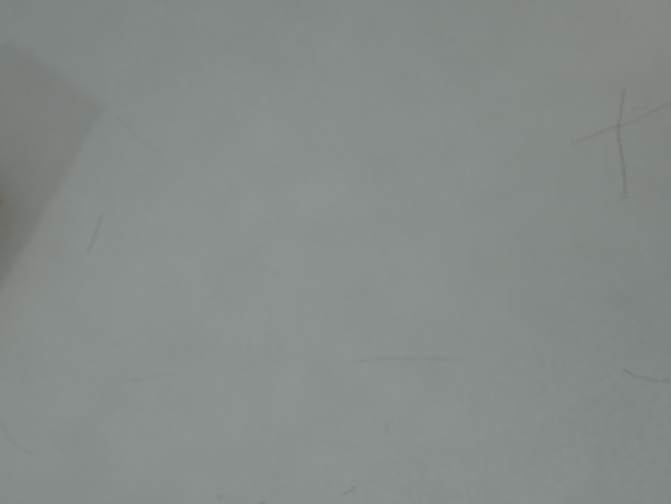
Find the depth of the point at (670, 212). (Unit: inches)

around 6.9 in

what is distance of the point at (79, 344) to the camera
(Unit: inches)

around 6.1 in

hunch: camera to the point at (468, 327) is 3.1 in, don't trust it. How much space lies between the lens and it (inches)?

around 6.7 in

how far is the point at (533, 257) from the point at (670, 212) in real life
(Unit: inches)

around 1.5 in

